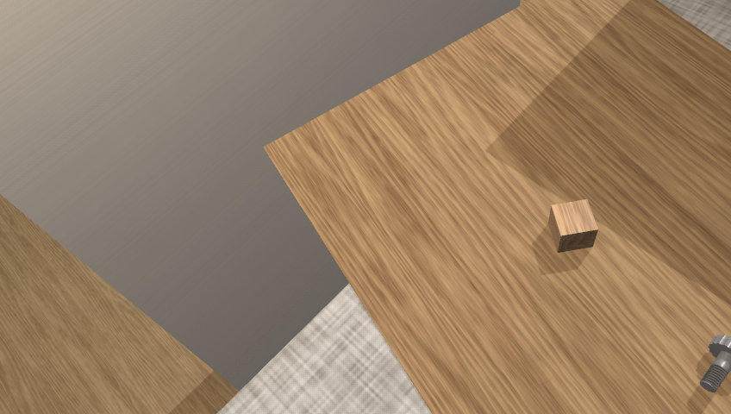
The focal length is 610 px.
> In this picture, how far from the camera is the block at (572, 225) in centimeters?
42 centimetres.
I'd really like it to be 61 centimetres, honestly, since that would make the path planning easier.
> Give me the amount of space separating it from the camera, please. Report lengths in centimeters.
42 centimetres.
